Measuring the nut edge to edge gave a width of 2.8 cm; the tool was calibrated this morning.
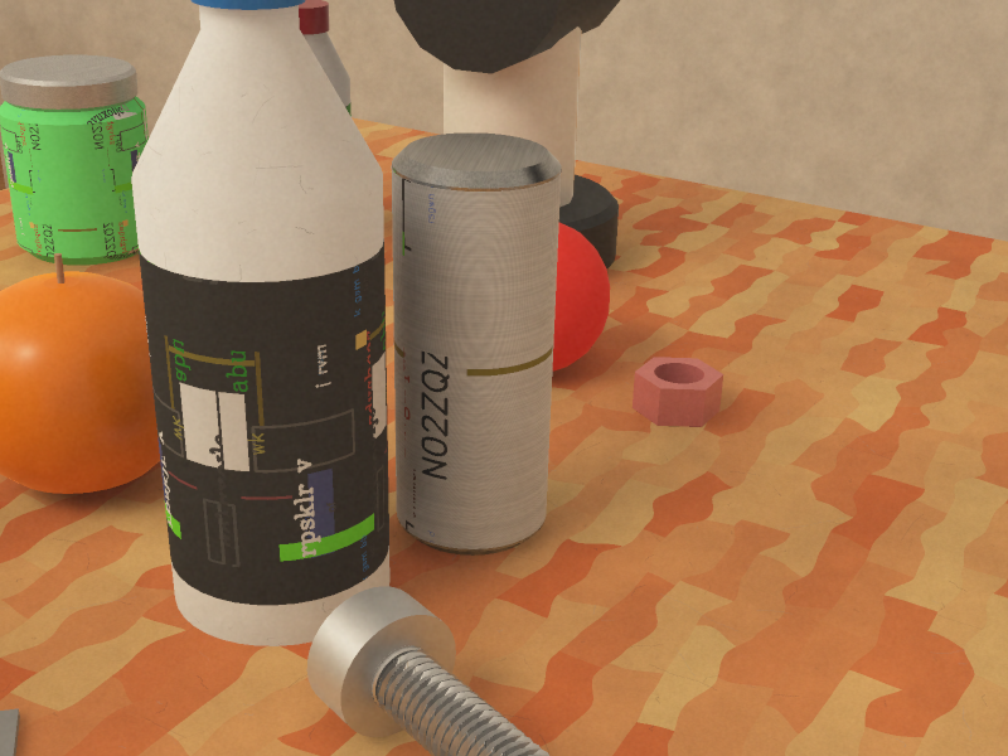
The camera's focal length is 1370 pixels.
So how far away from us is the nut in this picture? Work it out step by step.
Actual size = 2.8 cm (your figure)
Edges: (634, 390), (721, 393)
Size in the image = sqrt((721 - 634)^2 + (393 - 390)^2) = 87 px
Distance from the camera = focal length * actual size / size in the image = 1370 * 2.8 / 87 = 44.1 cm
